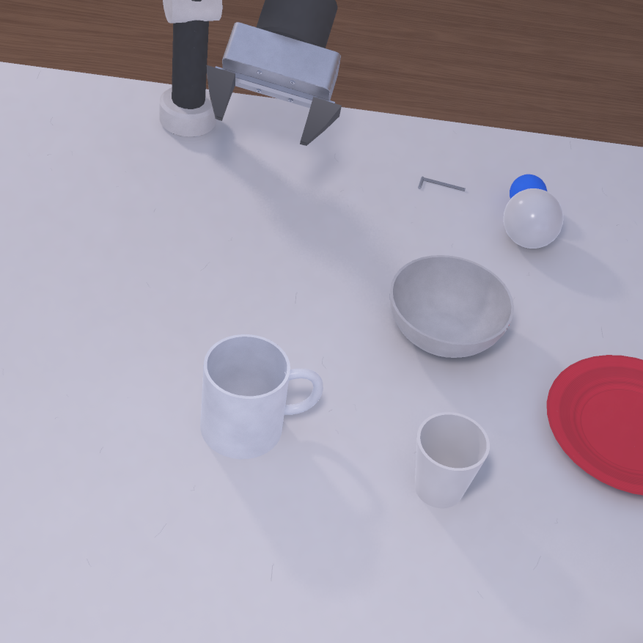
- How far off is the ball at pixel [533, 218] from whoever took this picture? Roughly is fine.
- The ball at pixel [533, 218] sits about 1.37 m away.
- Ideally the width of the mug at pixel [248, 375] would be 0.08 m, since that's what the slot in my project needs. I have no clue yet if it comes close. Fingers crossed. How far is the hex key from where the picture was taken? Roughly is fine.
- Maybe 1.47 m.
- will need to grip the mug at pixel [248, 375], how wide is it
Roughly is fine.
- 0.11 m wide.
